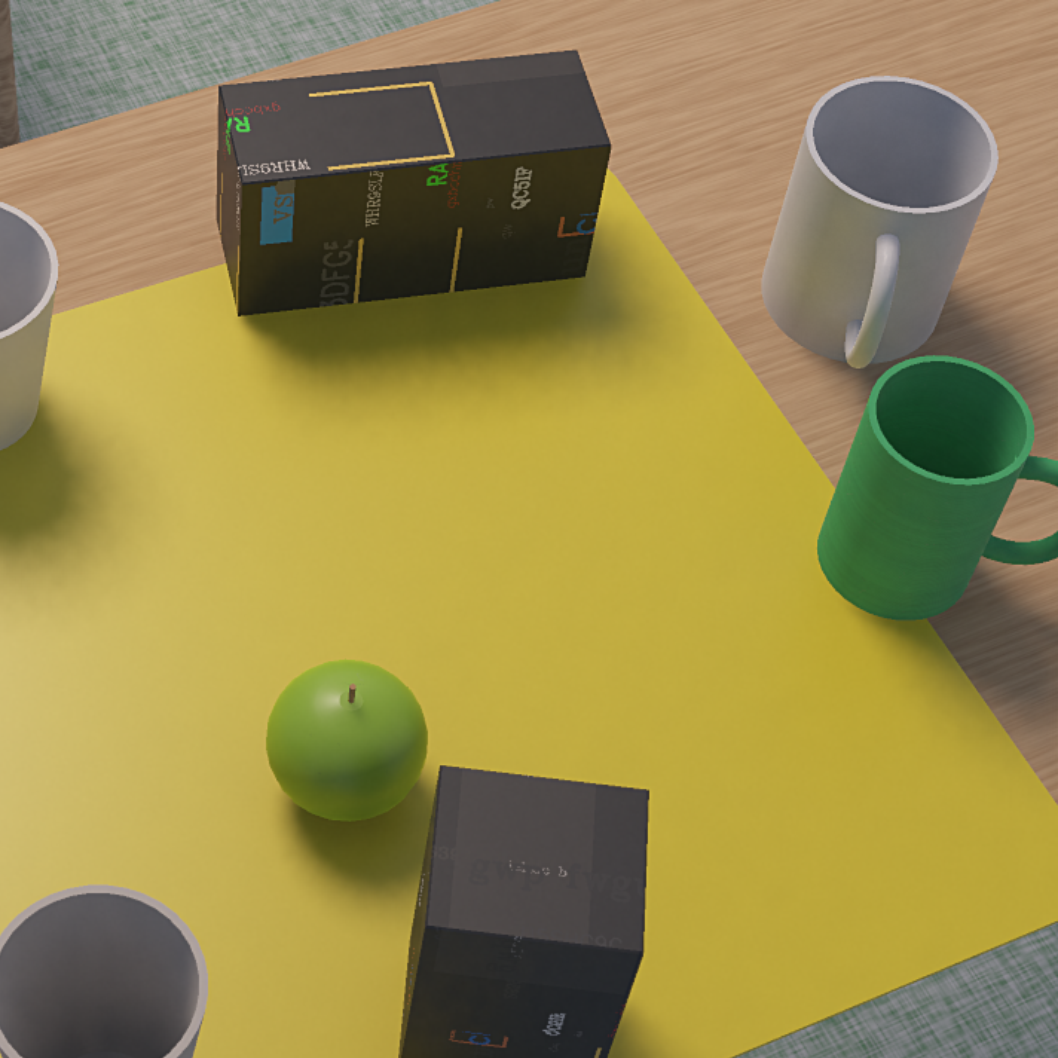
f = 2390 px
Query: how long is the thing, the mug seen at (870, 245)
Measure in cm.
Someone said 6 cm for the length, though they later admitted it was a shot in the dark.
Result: Roughly 13 cm at its longest.
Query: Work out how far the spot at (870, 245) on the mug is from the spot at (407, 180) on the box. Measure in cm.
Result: They're about 20.6 cm apart.
